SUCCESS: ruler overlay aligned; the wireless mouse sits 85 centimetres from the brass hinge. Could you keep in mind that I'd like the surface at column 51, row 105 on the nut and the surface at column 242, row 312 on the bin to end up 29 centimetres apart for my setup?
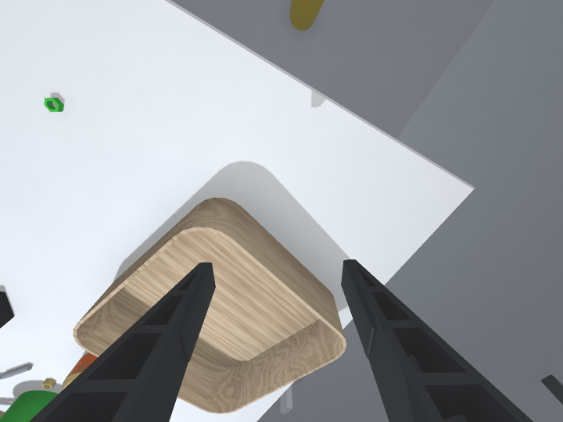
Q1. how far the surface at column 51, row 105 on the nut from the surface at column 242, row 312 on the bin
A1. Approximately 25.7 centimetres.

